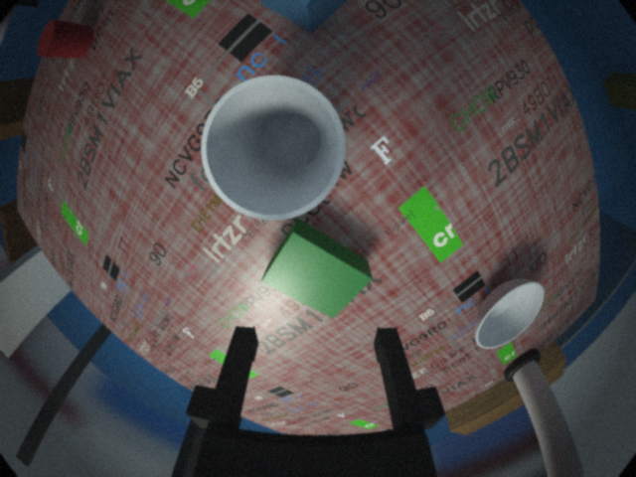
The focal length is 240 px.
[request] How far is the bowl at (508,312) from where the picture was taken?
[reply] 0.241 m
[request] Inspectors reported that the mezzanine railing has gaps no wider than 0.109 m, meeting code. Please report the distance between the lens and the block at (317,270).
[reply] 0.193 m
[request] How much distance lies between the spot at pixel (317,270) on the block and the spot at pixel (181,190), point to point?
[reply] 0.148 m
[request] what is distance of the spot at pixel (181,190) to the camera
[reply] 0.197 m
